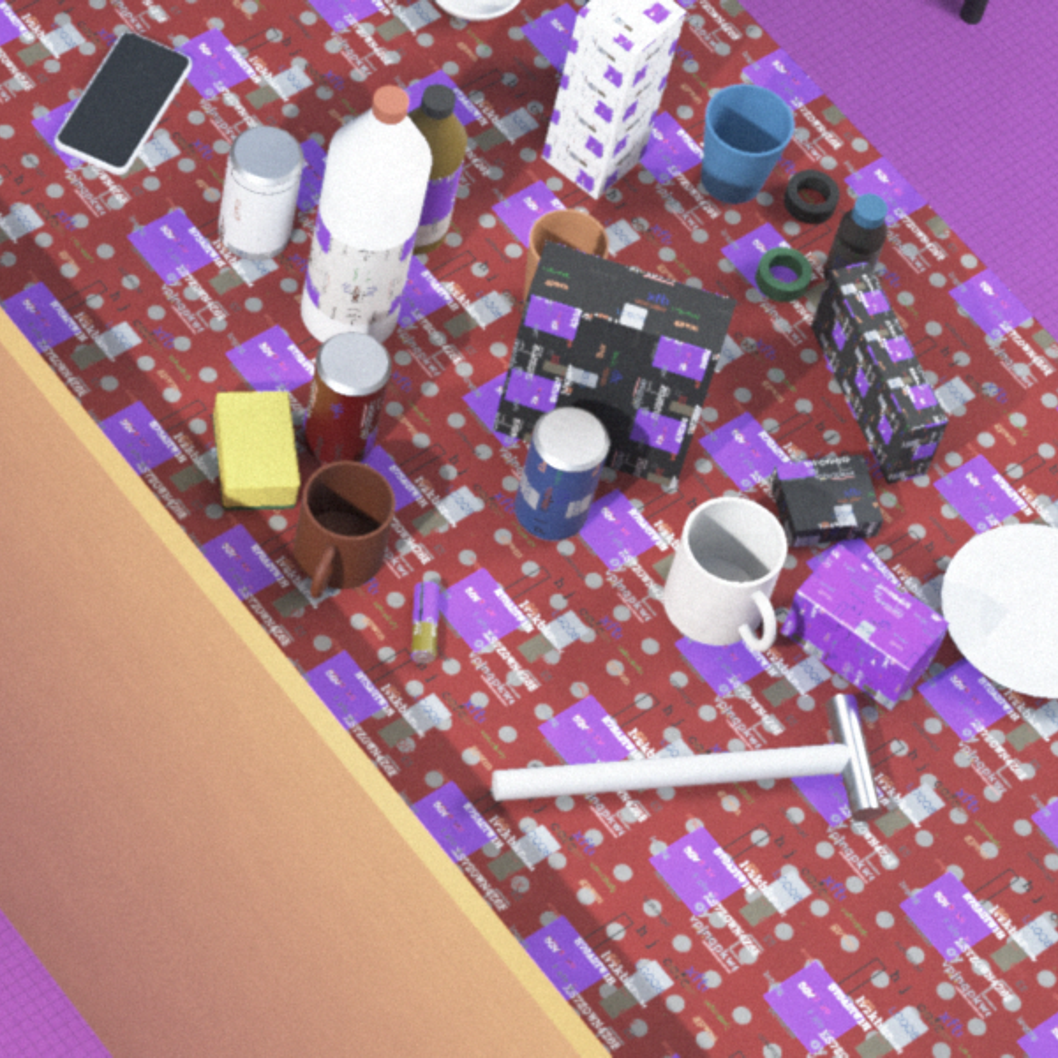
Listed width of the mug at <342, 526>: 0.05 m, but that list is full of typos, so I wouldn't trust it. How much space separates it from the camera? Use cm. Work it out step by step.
True size ≈ 7.7 cm
Edges: (299, 523), (387, 540)
Apparent size = √((387 - 299)² + (540 - 523)²) = 90 px
Focal length ≈ 4260 px
Distance = focal length × true size / apparent size = 4260 × 7.7 / 90 = 364.5 cm
